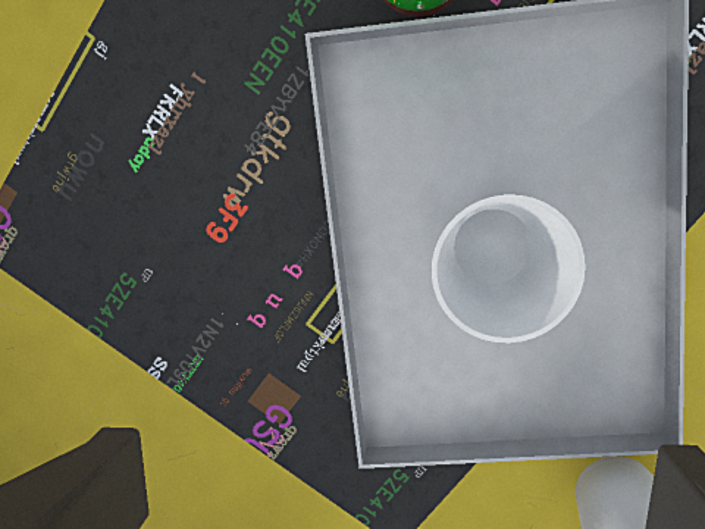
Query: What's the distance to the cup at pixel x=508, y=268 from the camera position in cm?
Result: Roughly 36.1 centimeters.
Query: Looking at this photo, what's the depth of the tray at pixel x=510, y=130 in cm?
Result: Roughly 34.5 centimeters.
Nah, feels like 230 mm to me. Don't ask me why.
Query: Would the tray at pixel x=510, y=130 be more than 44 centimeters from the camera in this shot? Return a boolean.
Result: False
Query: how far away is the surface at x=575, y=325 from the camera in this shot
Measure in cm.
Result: Roughly 36.6 centimeters.
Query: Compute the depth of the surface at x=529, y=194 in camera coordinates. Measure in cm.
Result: Roughly 35.2 centimeters.
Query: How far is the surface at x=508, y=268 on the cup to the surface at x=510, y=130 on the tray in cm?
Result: Roughly 9.5 centimeters.
